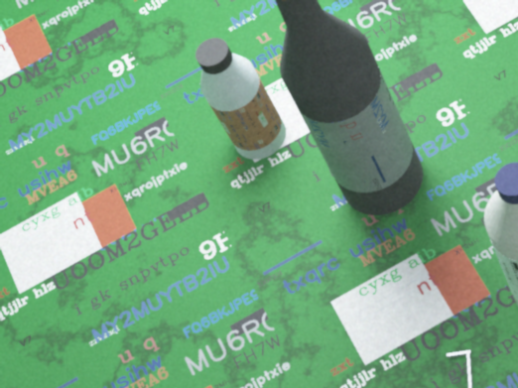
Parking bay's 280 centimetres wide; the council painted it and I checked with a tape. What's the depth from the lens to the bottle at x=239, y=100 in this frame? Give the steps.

Real size: about 4.9 cm
Edge pixels: (214, 111), (262, 83)
Apparent size = sqrt((262 - 214)^2 + (111 - 83)^2) = 56 px
Focal length: about 1700 px
Depth = focal length * real size / apparent size = 1700 * 4.9 / 56 = 148.8 cm
